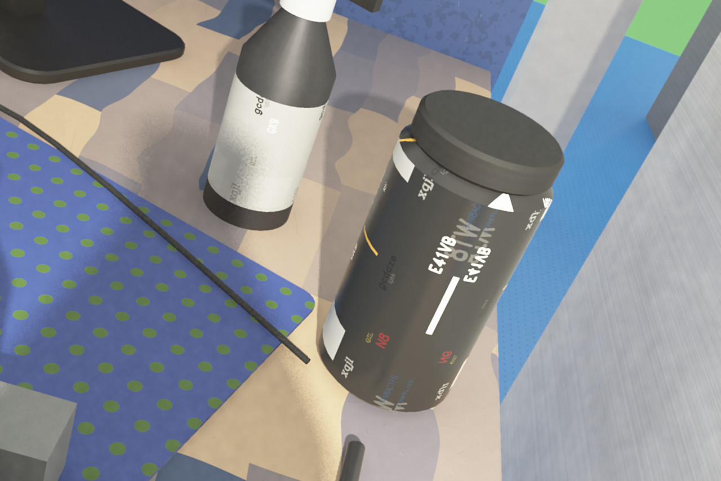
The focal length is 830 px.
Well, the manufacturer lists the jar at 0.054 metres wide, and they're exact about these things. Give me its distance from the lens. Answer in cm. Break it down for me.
Physical span ≈ 5.4 cm (your figure)
Opposite edges: (364, 225), (508, 282)
Span in the image = √((508 − 364)² + (282 − 225)²) = 155 px
Depth = focal length × physical span / span in the image = 830 × 5.4 / 155 = 28.9 cm
